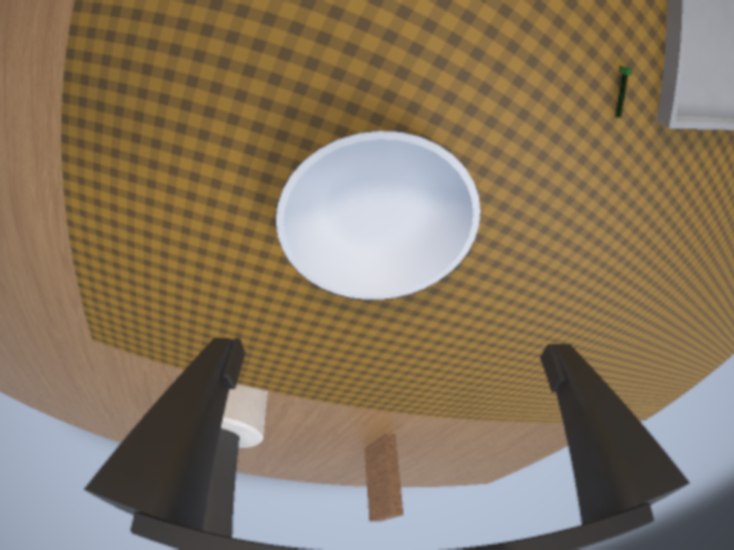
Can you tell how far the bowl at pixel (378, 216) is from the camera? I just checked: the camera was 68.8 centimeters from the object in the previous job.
16.7 centimeters
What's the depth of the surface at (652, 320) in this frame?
26.1 centimeters
